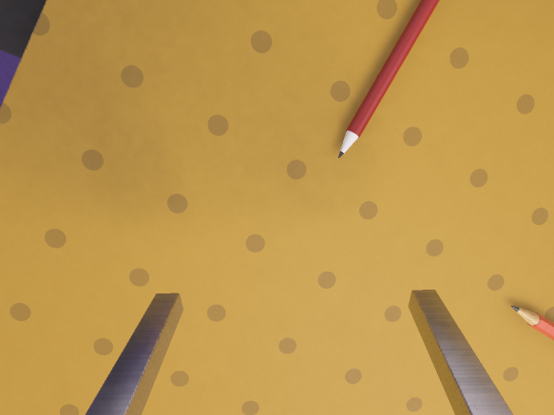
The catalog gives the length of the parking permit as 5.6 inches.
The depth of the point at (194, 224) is 6.9 inches.
